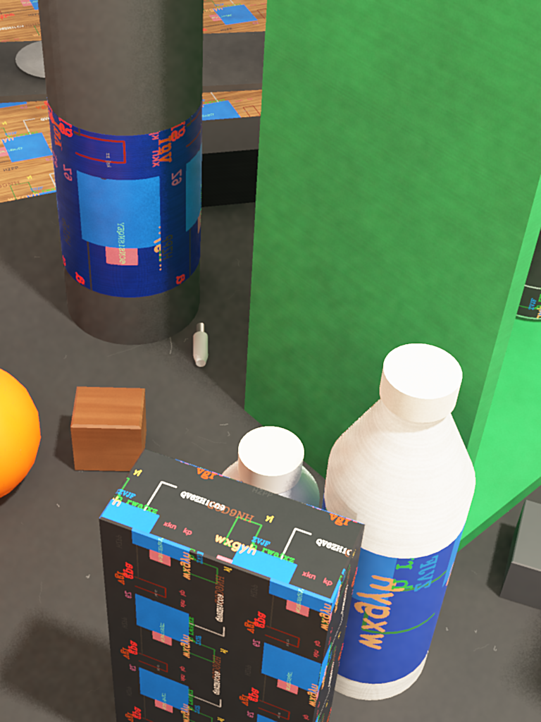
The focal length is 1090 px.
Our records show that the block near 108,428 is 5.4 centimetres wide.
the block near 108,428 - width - 5.4 centimetres
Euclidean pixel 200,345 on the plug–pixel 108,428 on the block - 14.4 centimetres
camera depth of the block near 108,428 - 76.7 centimetres
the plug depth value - 88.6 centimetres
